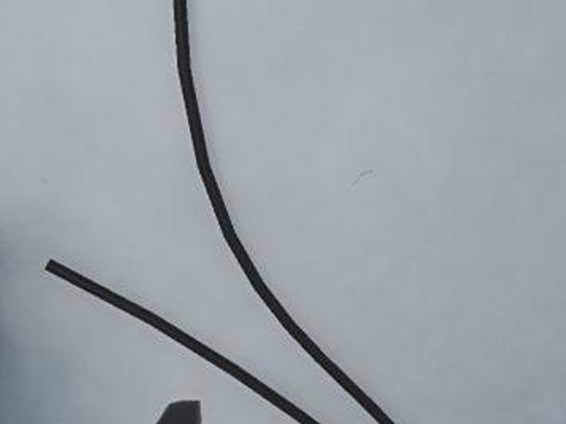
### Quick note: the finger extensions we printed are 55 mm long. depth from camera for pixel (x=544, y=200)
280 mm

